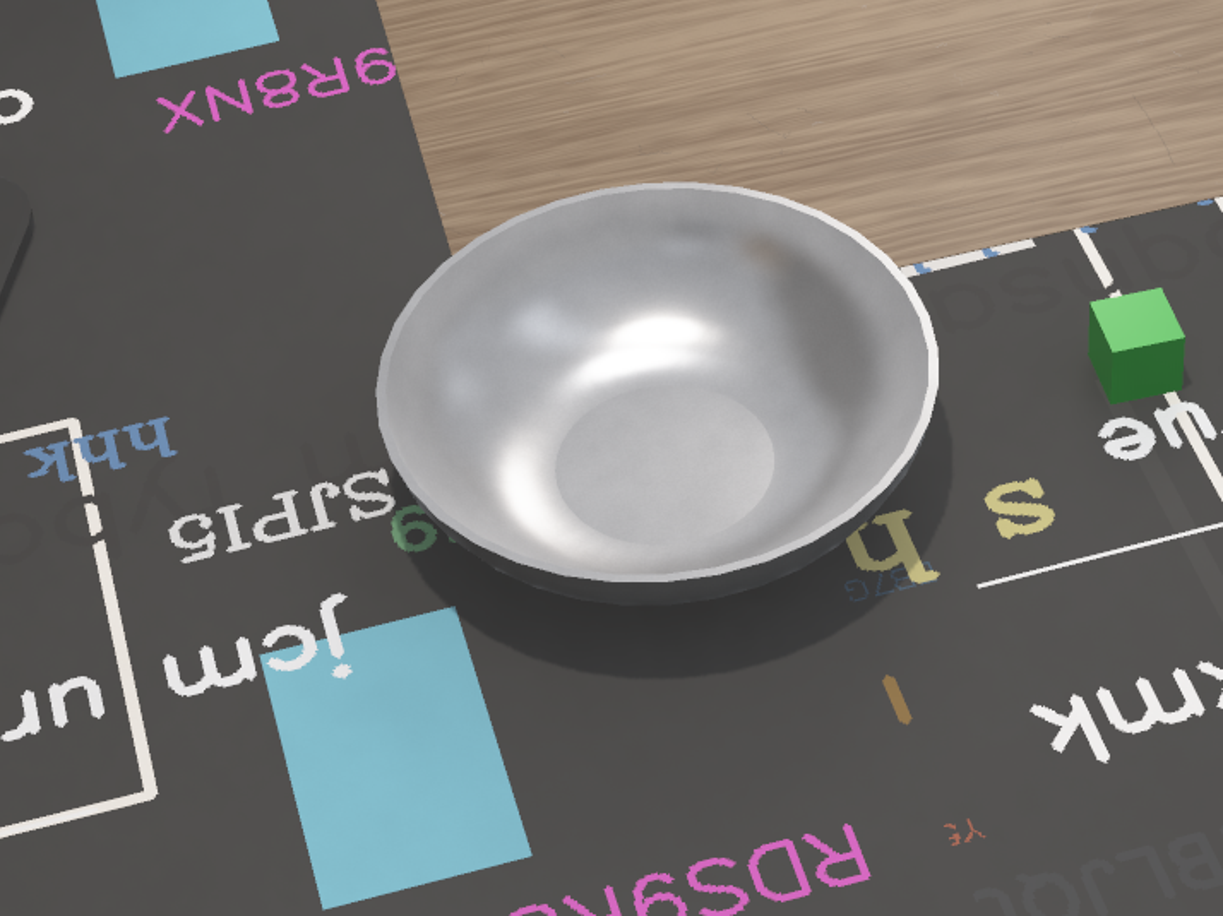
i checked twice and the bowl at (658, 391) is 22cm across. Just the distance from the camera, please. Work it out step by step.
Physical size ≈ 22.0 cm (as stated)
Edge pixels: (377, 392), (936, 392)
Size in the image = 936 - 377 = 559 px
Focal length ≈ 3340 px
Depth = focal length × physical size / size in the image = 3340 × 22.0 / 559 = 131.4 cm
